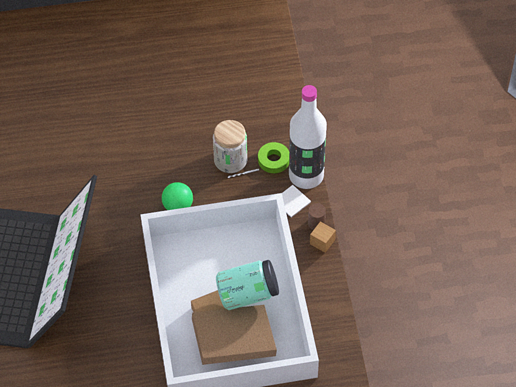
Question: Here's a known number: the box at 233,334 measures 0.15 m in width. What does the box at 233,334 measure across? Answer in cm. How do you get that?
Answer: True span ≈ 15.0 cm (from the question)
Answer: 15.0 cm
